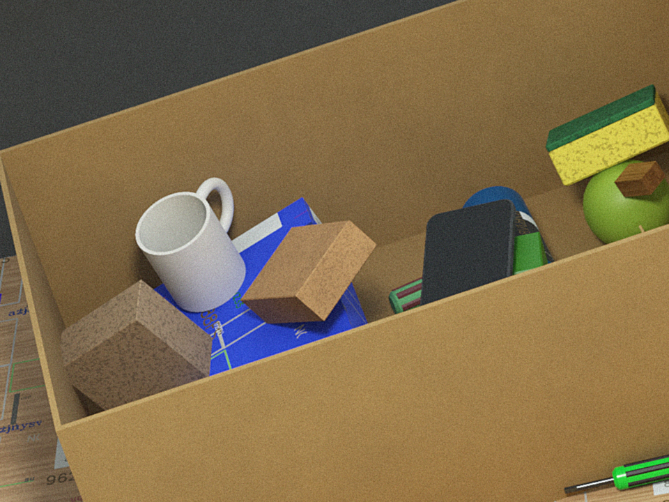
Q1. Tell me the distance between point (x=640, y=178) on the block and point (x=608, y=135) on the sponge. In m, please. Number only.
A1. 0.06

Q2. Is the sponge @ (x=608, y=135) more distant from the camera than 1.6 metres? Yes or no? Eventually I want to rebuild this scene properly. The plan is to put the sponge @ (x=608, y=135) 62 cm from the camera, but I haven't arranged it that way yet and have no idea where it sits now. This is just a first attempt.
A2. Yes.

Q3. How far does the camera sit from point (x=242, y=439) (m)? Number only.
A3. 2.21

